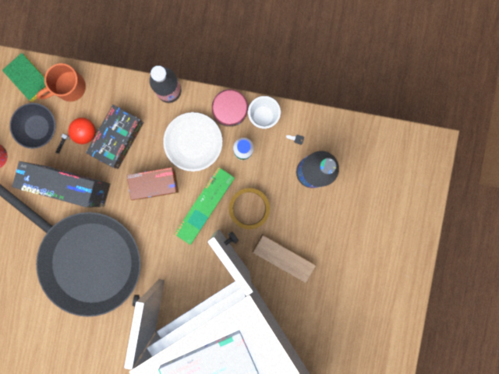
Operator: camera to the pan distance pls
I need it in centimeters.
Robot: 169 cm
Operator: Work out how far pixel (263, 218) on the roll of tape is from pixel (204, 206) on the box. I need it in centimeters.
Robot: 14 cm
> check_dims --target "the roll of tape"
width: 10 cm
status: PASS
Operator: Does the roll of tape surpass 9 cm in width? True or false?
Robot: True
